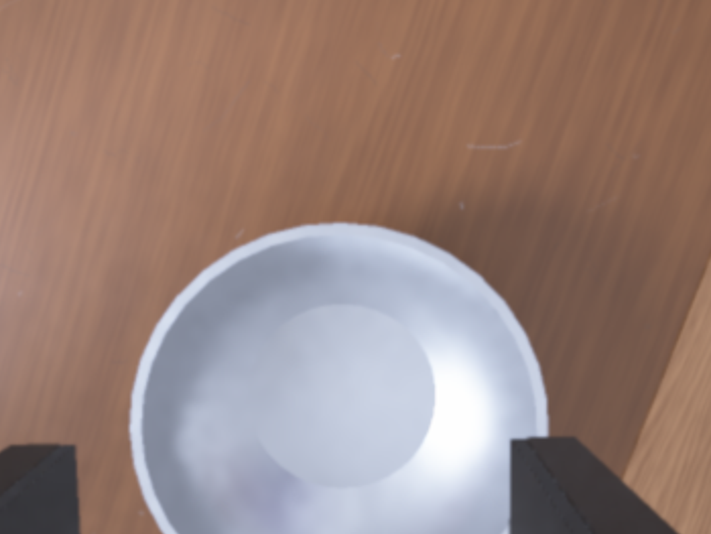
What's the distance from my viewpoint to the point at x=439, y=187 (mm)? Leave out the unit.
216
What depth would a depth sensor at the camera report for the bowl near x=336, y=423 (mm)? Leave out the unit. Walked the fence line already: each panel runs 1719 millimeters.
221
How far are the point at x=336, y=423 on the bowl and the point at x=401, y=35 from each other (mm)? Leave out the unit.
125
